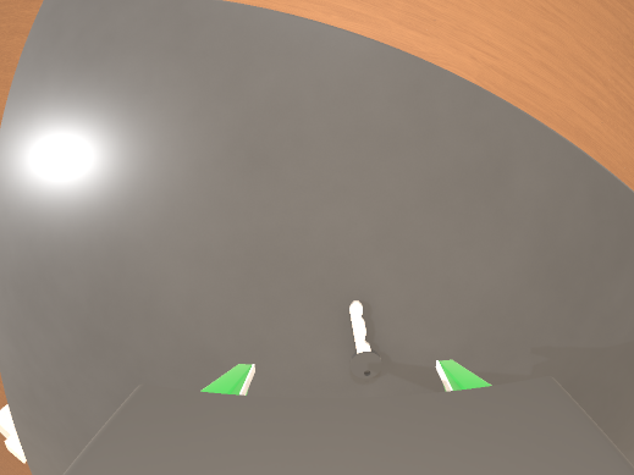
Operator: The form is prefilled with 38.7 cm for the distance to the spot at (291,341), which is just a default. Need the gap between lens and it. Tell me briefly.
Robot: Roughly 18.3 cm.
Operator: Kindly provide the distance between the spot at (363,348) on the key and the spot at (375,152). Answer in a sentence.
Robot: It's about 10.7 cm.
